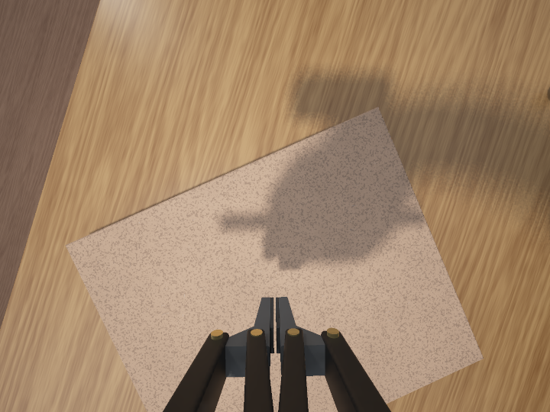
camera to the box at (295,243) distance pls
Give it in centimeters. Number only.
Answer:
17.9
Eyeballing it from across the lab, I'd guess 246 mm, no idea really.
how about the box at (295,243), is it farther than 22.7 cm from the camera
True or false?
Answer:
false
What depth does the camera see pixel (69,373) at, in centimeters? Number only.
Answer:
19.8
